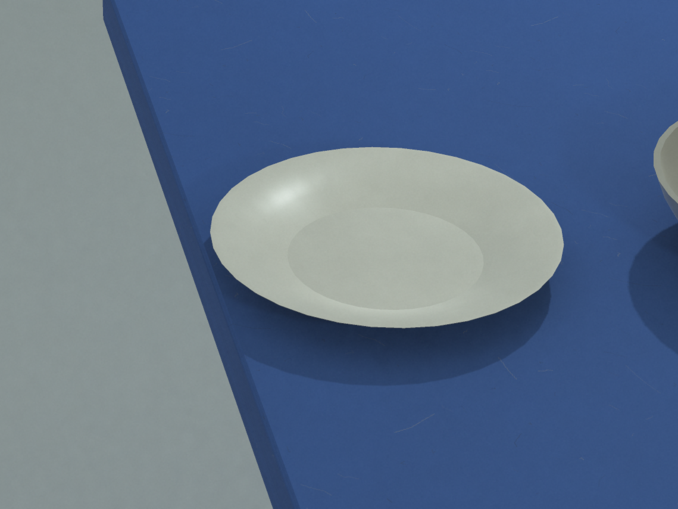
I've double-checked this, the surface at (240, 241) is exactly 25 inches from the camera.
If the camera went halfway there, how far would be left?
That would be 12.5 inches.

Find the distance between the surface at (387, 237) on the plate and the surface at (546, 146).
3.7 inches

